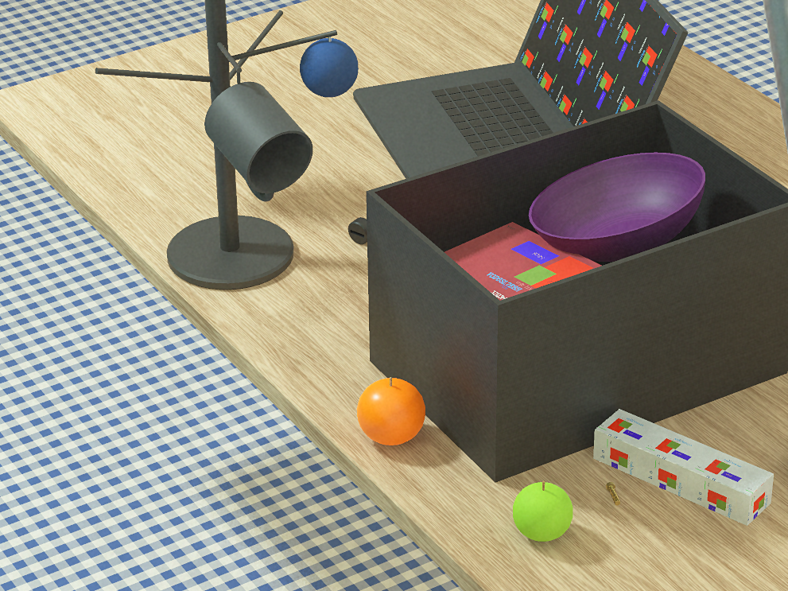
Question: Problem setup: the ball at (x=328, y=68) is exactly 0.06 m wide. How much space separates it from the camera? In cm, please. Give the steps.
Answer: Real size: about 6.0 cm (from the question)
Edges: (300, 68), (358, 68)
Size in the image = 358 - 300 = 58 px
Focal length: about 2340 px
Distance = focal length * real size / size in the image = 2340 * 6.0 / 58 = 242.1 cm
